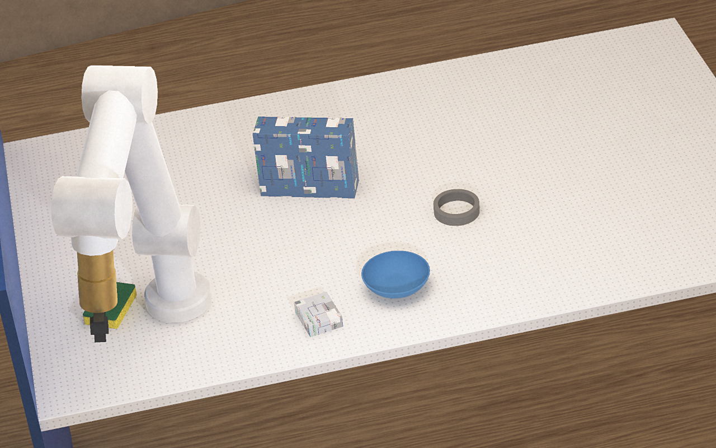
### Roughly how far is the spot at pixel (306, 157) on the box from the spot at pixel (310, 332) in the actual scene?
approximately 0.46 m

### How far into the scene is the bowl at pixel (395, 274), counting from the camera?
approximately 3.83 m

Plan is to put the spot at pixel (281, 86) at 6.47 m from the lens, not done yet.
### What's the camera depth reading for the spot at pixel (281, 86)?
approximately 6.05 m

